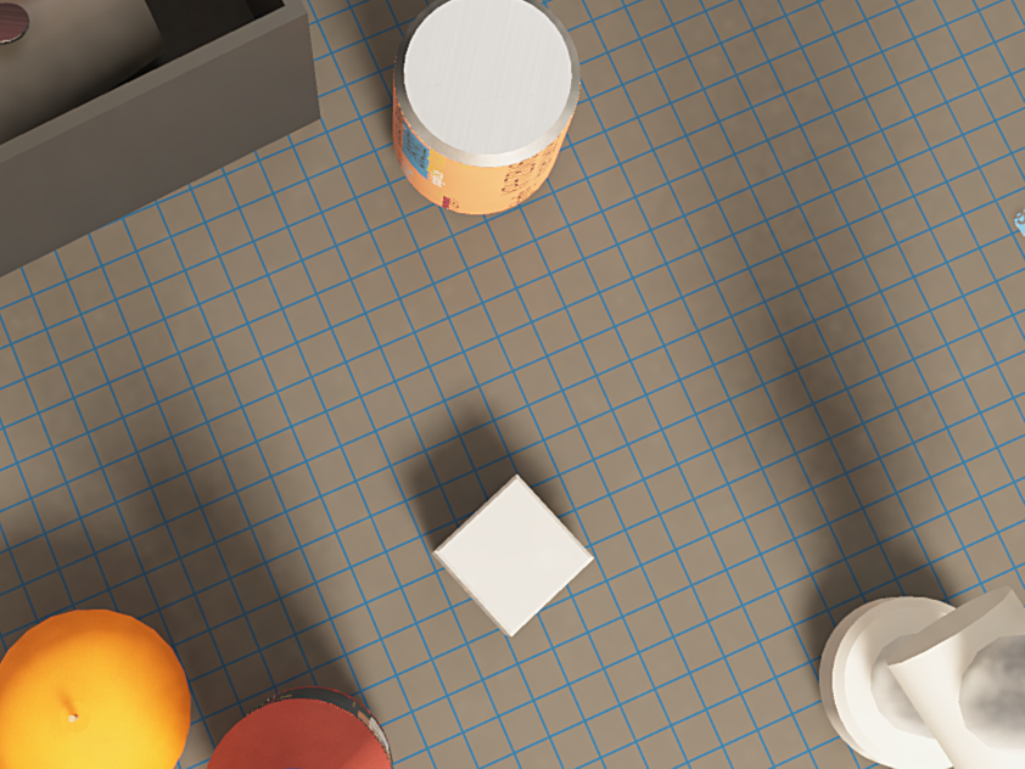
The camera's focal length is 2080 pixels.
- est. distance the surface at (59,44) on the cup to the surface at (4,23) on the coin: 2.5 cm
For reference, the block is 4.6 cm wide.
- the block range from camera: 84.1 cm
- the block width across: 4.6 cm
